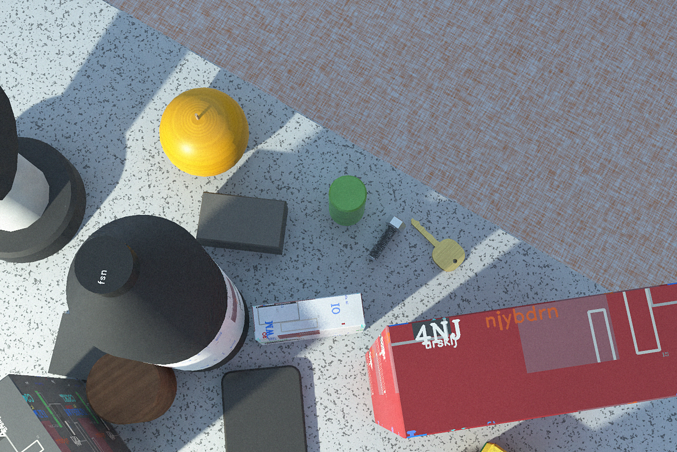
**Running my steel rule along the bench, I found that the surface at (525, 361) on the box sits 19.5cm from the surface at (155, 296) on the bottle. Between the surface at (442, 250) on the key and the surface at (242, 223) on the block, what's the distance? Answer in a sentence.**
From the surface at (442, 250) on the key to the surface at (242, 223) on the block it is 17.3cm.

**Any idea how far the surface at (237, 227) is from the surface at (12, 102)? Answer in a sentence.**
The 3D distance between the surface at (237, 227) and the surface at (12, 102) comes to 24.2cm.

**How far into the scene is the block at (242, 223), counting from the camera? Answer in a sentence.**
The camera is separated from the block at (242, 223) by 67.7cm.

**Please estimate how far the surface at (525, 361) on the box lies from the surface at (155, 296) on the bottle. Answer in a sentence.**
The vector from the surface at (525, 361) on the box to the surface at (155, 296) on the bottle has a length of 19.5cm.

